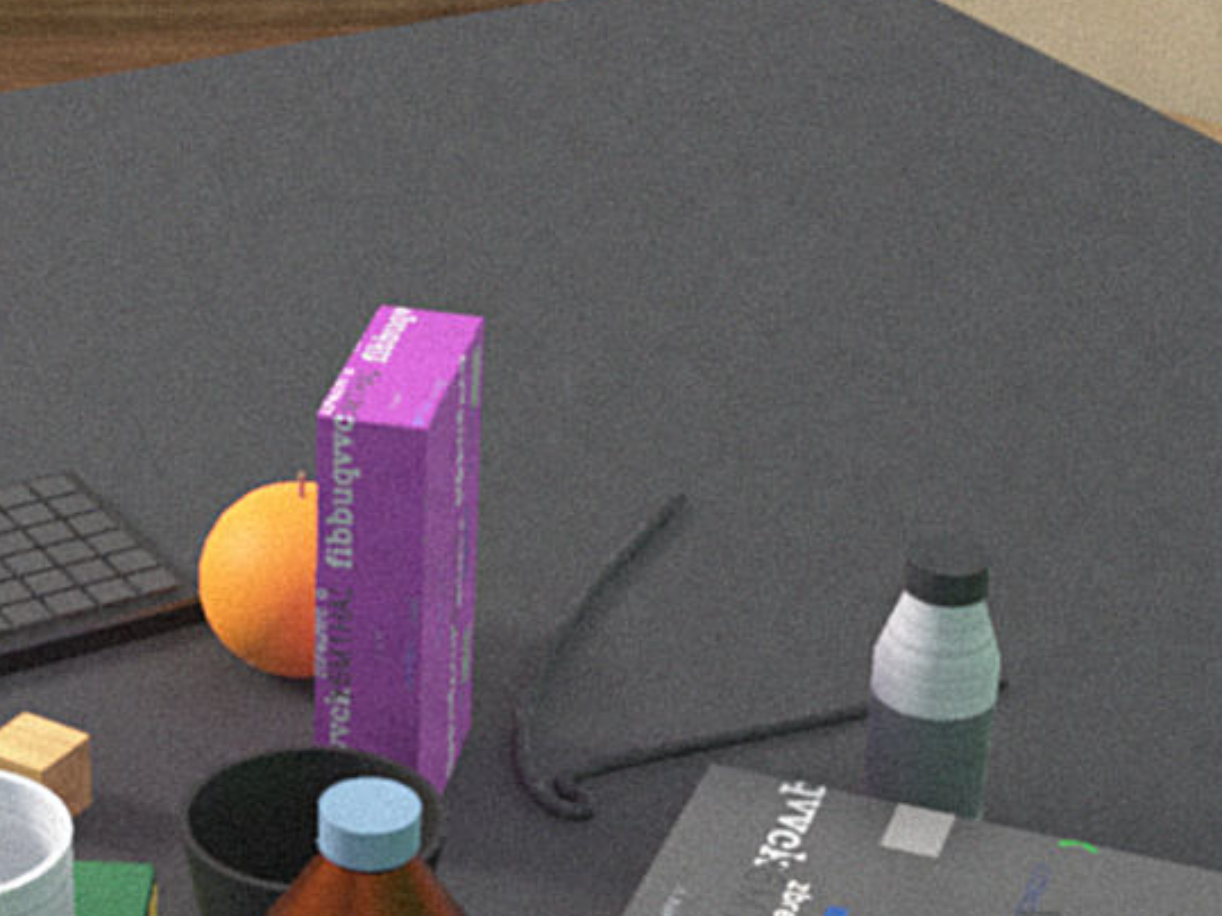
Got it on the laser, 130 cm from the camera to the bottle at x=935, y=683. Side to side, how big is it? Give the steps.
Distance from the camera ≈ 130.0 cm, as given
Edge pixels: (873, 666), (997, 681)
Size in pixels = sqrt((997 - 873)^2 + (681 - 666)^2) = 125 px
Focal length ≈ 3380 px
Physical size = distance from the camera * size in pixels / focal length = 130.0 * 125 / 3380 = 4.8 cm
